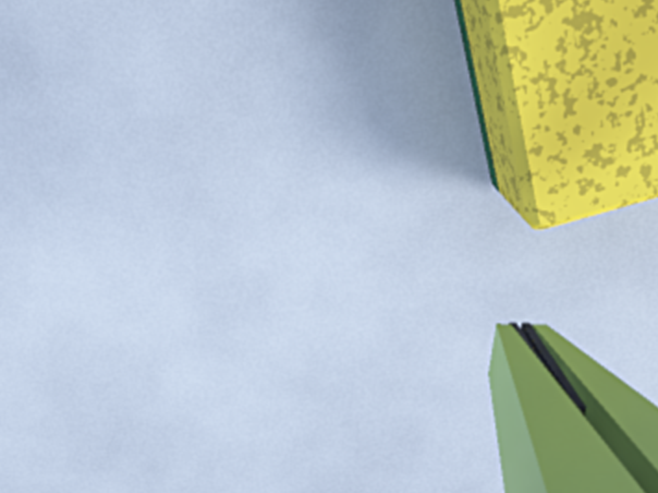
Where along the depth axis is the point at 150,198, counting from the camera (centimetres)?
21 centimetres

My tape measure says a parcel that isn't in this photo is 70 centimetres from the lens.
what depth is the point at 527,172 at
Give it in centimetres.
18 centimetres

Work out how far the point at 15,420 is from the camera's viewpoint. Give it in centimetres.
23 centimetres

